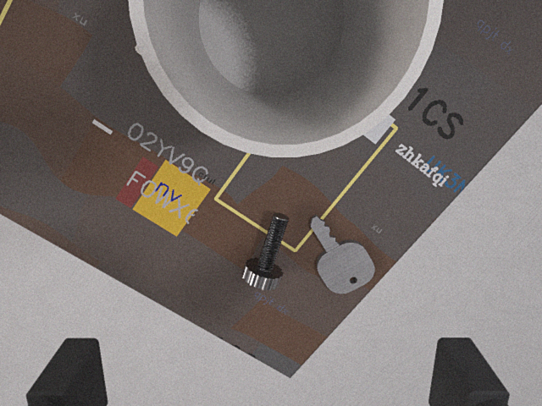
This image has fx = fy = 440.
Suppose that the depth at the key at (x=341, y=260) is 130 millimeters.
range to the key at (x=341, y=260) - 130 millimeters.
